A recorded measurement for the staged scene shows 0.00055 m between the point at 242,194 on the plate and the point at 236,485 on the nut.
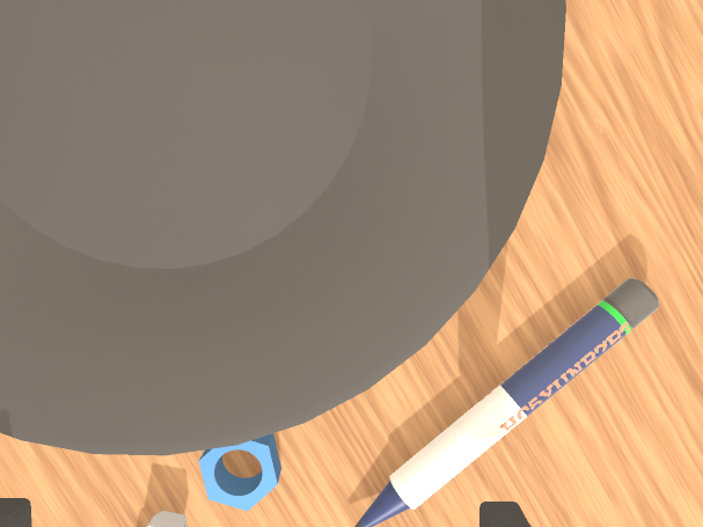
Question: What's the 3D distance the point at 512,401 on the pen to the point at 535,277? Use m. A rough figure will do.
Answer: ~0.03 m

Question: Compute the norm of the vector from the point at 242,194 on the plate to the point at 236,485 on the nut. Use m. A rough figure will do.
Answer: That 0.00055 m doesn't fit this picture. I'd estimate 0.07 m.

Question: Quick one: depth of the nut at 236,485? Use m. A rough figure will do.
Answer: Its depth is about 0.13 m.

